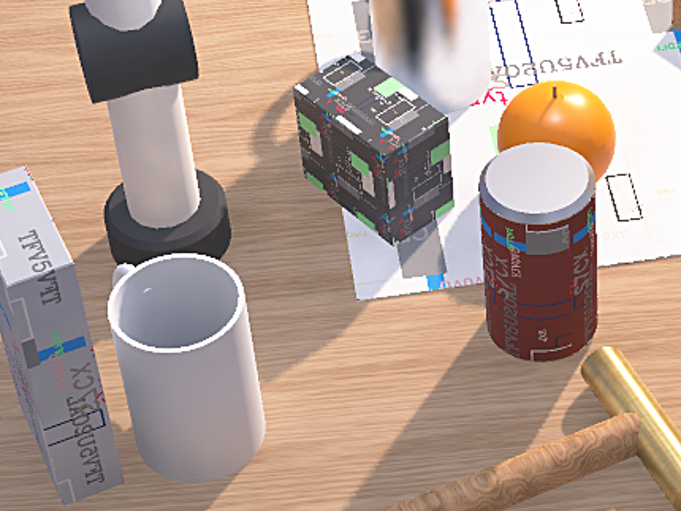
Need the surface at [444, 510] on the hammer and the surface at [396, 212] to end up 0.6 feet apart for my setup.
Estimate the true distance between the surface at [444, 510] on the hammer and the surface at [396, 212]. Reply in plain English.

Just about 0.8 feet.

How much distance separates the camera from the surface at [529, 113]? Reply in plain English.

It's about 4.8 feet away.

